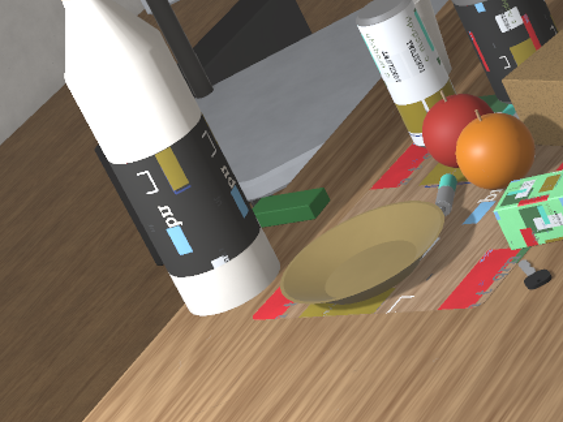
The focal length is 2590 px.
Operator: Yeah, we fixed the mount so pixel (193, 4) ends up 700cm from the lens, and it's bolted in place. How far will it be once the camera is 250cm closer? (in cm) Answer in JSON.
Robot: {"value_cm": 450}
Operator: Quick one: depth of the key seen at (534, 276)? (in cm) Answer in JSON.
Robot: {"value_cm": 245}
